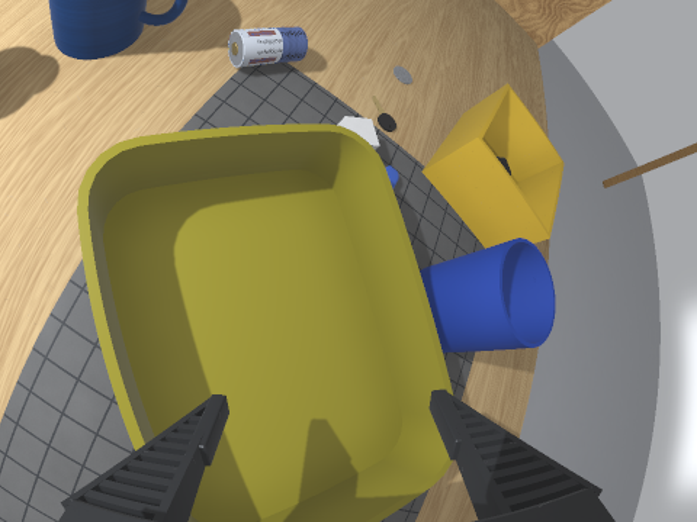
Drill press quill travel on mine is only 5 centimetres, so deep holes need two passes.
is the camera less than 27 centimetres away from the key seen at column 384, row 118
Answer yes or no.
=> no
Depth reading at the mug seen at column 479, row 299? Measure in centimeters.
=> 22 centimetres
